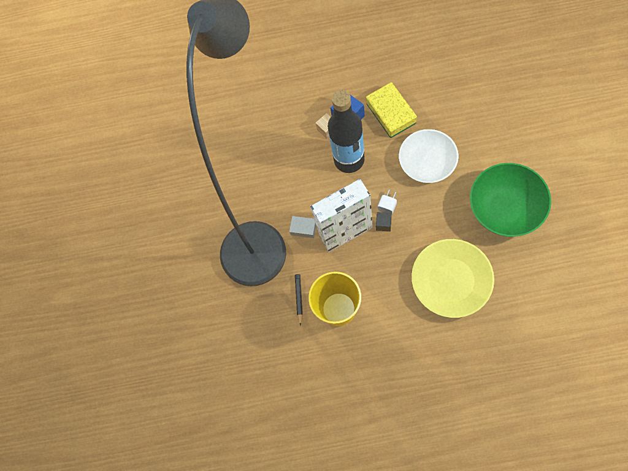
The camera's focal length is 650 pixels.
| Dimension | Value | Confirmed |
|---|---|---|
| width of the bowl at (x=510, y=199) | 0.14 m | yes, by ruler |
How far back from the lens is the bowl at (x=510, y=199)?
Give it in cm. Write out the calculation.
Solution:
Physical span ~ 14.0 cm (given)
Edges: (470, 199), (551, 199)
Apparent span = 551 - 470 = 81 px
Depth = focal length * physical span / apparent span = 650 * 14.0 / 81 = 112.3 cm
